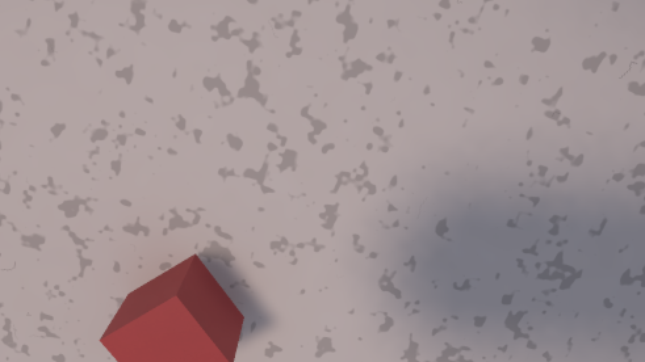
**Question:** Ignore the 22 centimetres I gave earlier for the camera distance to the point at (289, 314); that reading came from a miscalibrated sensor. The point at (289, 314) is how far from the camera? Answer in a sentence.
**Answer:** In camera coordinates, the point at (289, 314) has a depth of 22.4 centimetres.

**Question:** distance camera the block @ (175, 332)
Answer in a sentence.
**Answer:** The range from the camera to the block @ (175, 332) is 19.1 centimetres.

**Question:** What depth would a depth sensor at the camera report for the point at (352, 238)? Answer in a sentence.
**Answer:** Relative to the camera, the point at (352, 238) sits at a depth of 21.4 centimetres.

